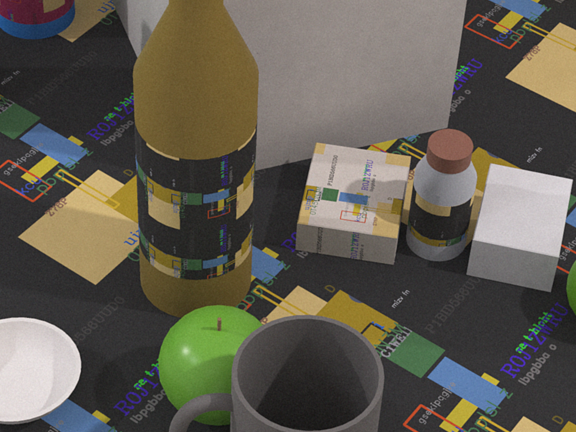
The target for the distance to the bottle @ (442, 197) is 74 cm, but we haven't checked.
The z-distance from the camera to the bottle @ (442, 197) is 111 cm.
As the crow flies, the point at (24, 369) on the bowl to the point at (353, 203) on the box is 25.4 cm.
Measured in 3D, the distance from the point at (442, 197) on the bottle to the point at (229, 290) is 15.5 cm.
